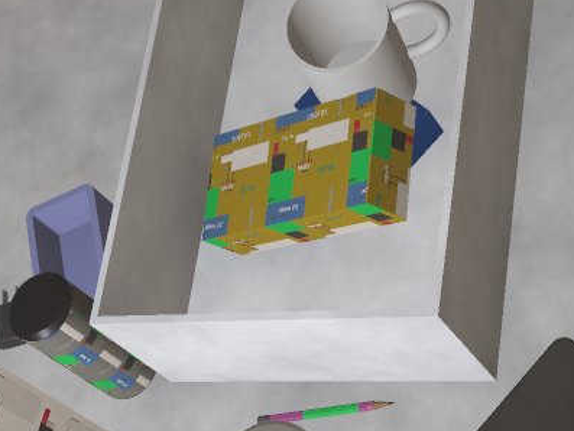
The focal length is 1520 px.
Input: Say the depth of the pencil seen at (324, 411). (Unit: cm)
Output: Roughly 108.7 cm.
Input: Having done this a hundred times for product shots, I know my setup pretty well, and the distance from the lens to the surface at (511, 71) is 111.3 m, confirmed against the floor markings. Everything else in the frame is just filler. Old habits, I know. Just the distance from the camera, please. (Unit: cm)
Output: It looks closer to 111.3 cm, so I'd double-check that 111.3 m.
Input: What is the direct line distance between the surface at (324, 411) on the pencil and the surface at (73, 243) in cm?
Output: Roughly 29.1 cm.
